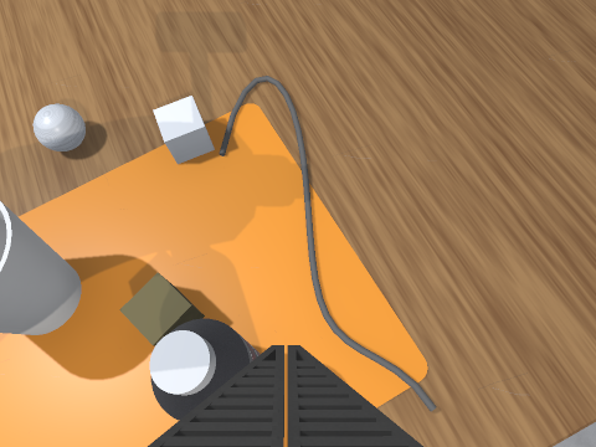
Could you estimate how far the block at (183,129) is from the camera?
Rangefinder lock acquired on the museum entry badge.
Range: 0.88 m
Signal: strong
Estimated at 0.381 m.

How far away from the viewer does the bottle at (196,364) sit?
Roughly 0.219 m.

